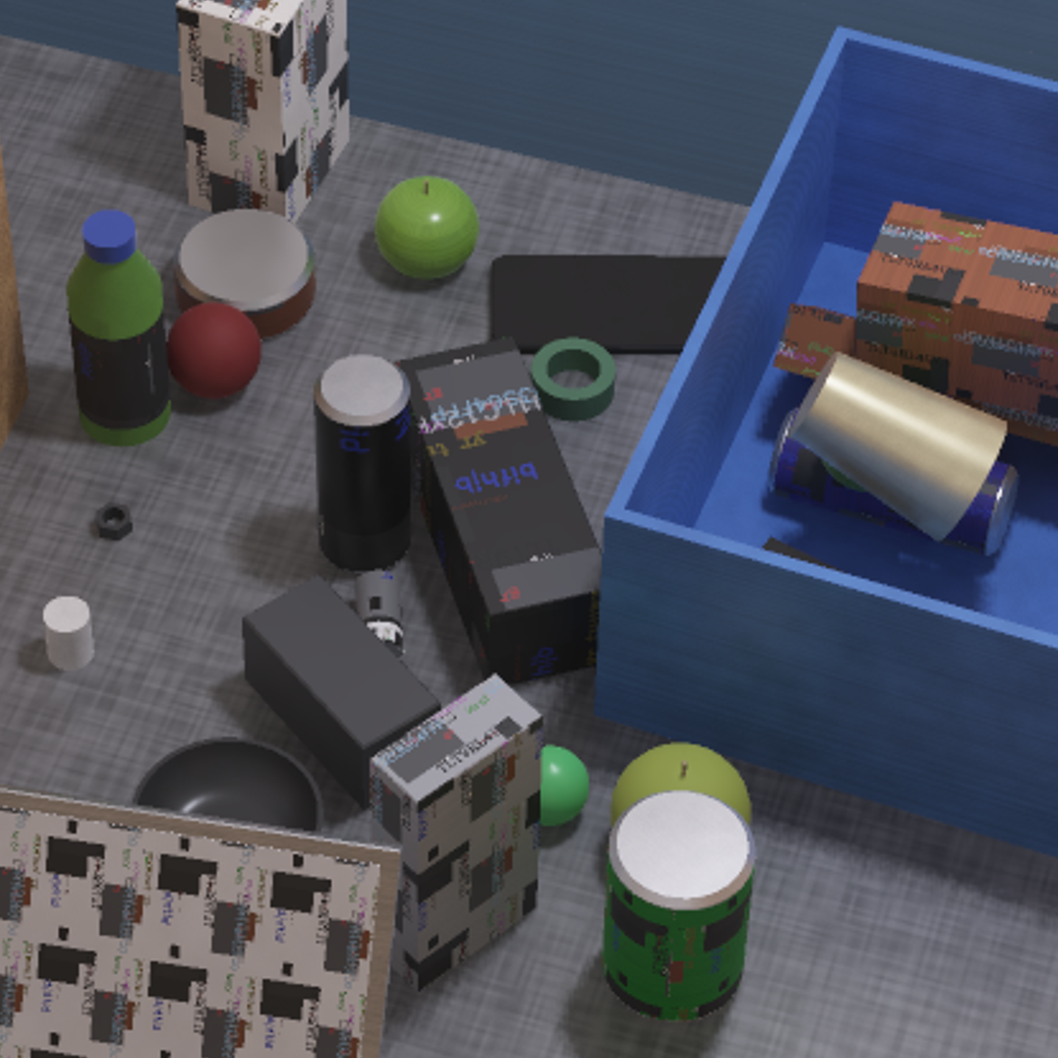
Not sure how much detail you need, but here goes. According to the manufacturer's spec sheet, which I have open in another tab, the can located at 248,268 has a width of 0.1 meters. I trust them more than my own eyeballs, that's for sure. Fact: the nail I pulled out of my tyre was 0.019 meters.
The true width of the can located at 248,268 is 0.1 meters.
